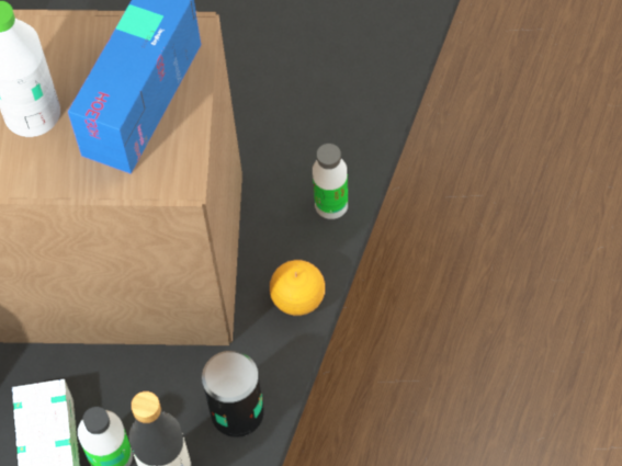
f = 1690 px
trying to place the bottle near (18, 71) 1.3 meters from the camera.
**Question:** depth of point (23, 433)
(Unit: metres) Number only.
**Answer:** 2.02

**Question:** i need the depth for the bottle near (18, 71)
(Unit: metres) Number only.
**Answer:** 1.76

